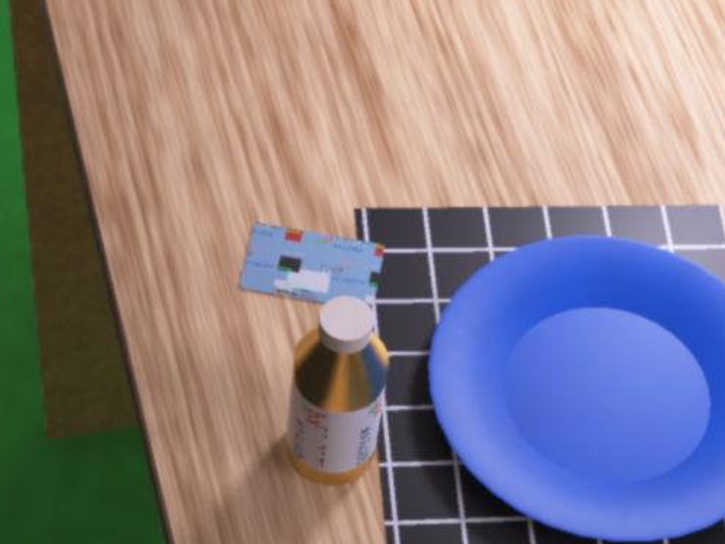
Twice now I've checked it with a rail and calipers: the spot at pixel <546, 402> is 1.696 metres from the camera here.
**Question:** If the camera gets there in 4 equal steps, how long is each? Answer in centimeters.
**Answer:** That comes to 42.4cm.

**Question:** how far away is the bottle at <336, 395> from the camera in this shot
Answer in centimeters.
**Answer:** It's 153.6cm away.

